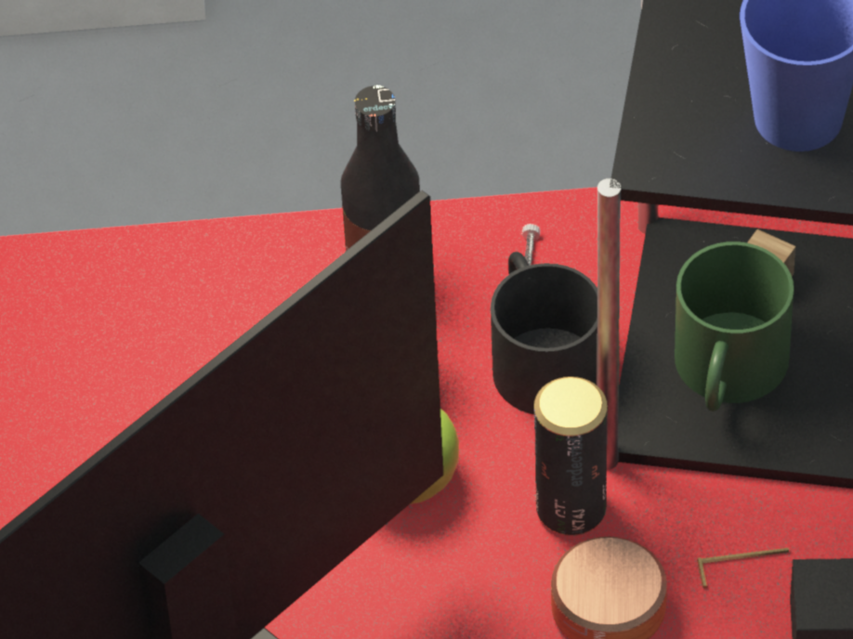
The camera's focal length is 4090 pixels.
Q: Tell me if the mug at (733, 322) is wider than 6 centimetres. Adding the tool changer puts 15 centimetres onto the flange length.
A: yes
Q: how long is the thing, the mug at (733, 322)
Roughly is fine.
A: about 12 centimetres
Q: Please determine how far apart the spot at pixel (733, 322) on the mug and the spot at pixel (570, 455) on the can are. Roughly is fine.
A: about 25 centimetres
